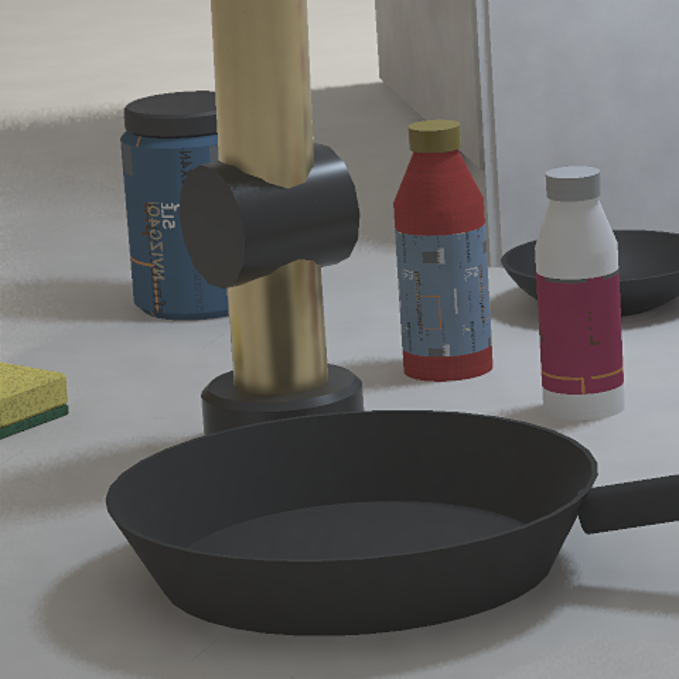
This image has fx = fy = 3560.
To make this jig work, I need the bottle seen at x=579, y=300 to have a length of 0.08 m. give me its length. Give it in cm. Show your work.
Depth: about 196.1 cm
Edge pixels: (572, 167), (584, 419)
Size in pixels = sqrt((584 - 572)^2 + (419 - 167)^2) = 252 px
True size = depth * size in pixels / focal length = 196.1 * 252 / 3560 = 13.9 cm
